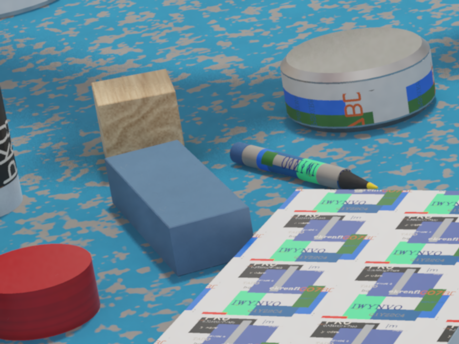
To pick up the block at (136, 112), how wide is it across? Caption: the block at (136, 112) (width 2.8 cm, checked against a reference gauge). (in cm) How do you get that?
Real span = 2.8 cm, as given
There's nothing to calculate: the width is 2.8 cm.
